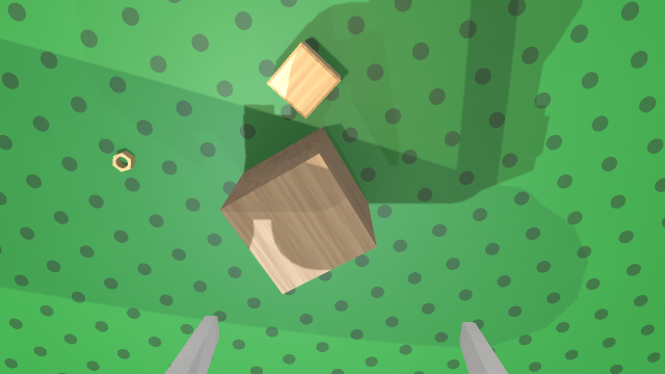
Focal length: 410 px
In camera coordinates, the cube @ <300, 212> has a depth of 0.186 m.
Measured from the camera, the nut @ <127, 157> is 0.226 m away.
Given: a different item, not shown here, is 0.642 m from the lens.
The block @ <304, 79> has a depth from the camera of 0.192 m.
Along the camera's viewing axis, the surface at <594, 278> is 0.258 m out.
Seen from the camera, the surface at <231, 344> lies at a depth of 0.277 m.
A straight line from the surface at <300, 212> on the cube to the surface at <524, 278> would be 0.159 m long.
